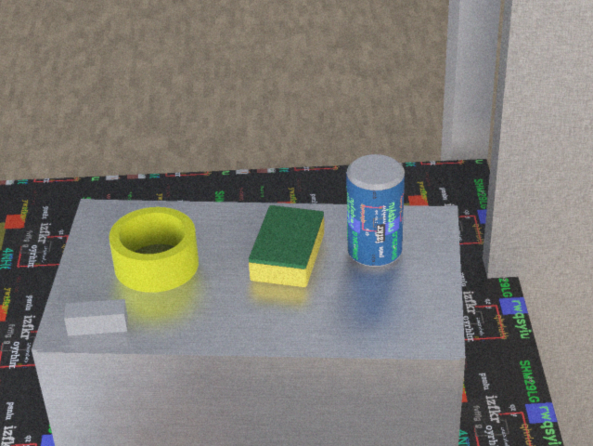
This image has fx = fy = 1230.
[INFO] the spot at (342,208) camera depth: 1.5 m
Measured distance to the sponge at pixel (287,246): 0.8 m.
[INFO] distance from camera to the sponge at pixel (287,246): 0.8 m
